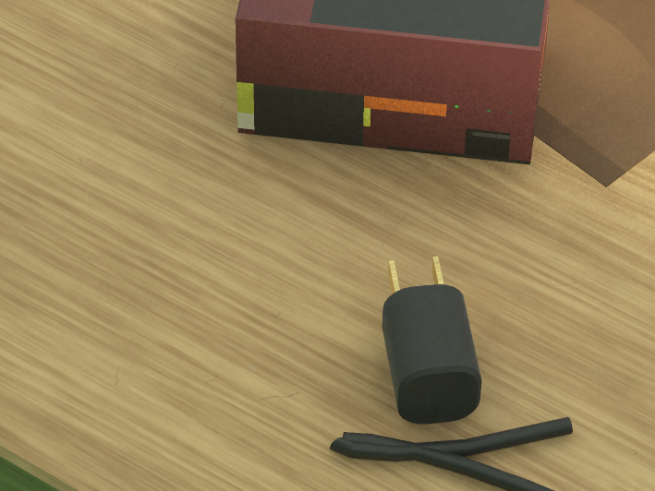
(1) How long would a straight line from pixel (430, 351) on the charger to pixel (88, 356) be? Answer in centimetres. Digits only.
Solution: 10.1
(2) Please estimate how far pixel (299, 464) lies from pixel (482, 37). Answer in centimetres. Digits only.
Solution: 13.7
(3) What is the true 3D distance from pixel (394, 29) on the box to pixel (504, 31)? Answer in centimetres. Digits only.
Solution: 3.2
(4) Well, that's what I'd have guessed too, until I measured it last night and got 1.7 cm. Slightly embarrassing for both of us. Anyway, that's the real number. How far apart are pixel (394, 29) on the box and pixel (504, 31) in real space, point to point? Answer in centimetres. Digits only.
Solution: 1.7
